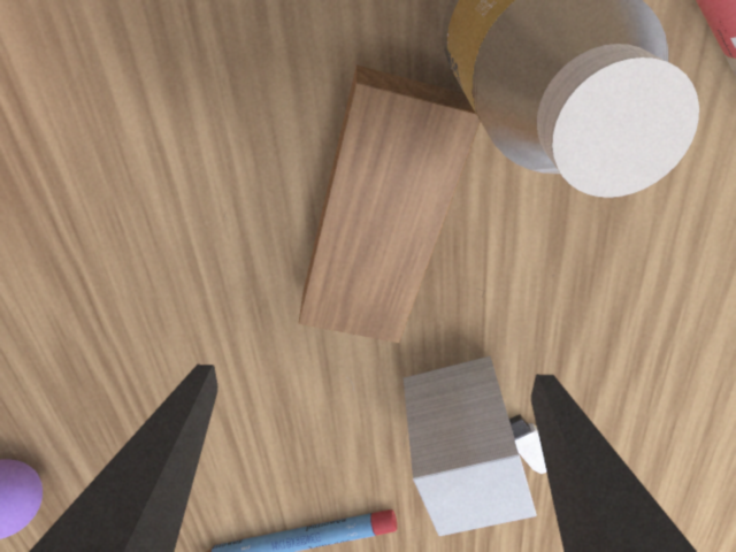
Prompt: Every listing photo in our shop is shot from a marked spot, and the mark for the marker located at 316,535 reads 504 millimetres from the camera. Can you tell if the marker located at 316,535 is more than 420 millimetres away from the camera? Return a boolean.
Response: true

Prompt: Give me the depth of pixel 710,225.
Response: 358 millimetres

